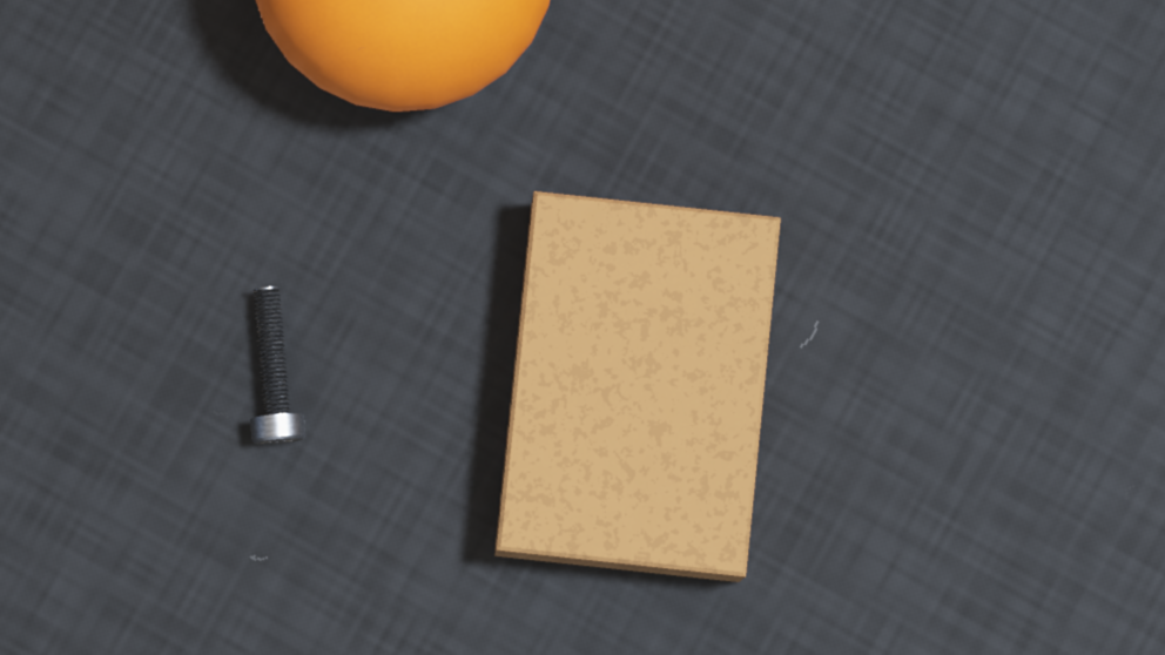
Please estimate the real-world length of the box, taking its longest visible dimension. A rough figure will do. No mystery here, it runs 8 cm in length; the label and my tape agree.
8 cm
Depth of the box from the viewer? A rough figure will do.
106 cm
